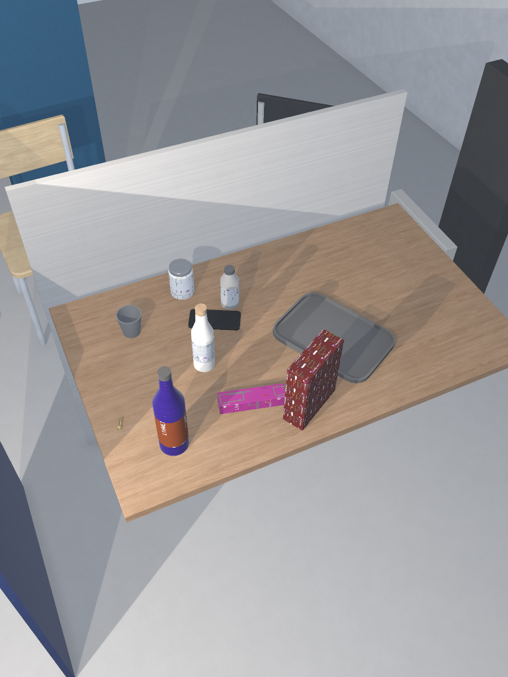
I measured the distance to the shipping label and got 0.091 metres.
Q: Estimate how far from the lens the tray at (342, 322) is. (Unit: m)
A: Estimated at 2 metres.
